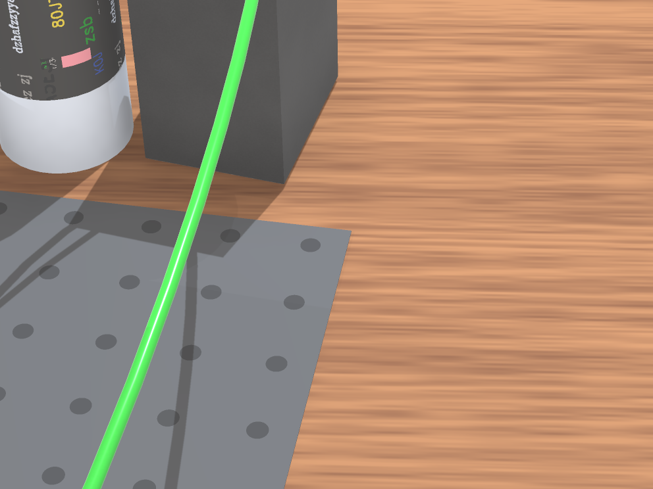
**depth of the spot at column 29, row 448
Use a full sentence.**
Relative to the camera, the spot at column 29, row 448 sits at a depth of 605 millimeters.

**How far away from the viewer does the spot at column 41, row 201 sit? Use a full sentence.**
The range from the camera to the spot at column 41, row 201 is 705 millimeters.

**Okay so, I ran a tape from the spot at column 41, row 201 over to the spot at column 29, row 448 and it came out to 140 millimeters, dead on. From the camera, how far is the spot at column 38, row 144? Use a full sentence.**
Seen from the camera, the spot at column 38, row 144 lies at a depth of 723 millimeters.

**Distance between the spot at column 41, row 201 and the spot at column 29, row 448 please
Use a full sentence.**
The distance from the spot at column 41, row 201 to the spot at column 29, row 448 is 140 millimeters.

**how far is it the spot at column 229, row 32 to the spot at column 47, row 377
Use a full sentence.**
A straight line from the spot at column 229, row 32 to the spot at column 47, row 377 would be 157 millimeters long.

